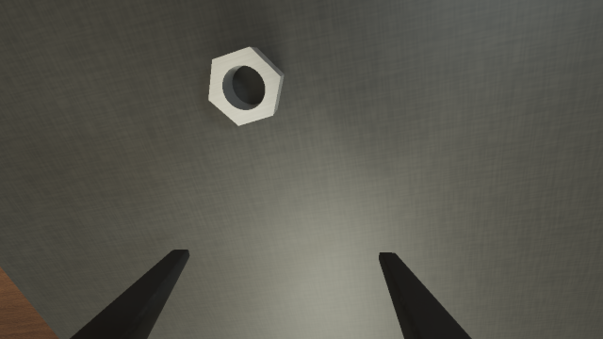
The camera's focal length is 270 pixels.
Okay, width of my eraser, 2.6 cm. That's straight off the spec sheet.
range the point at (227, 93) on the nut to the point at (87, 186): 12 cm
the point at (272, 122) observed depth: 15 cm
